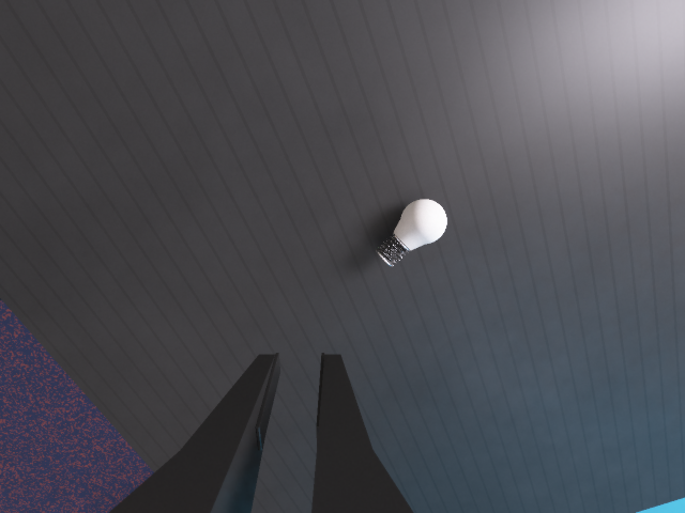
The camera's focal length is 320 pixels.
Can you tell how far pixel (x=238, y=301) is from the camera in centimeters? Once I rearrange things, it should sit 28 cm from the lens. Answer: 23.9 cm.
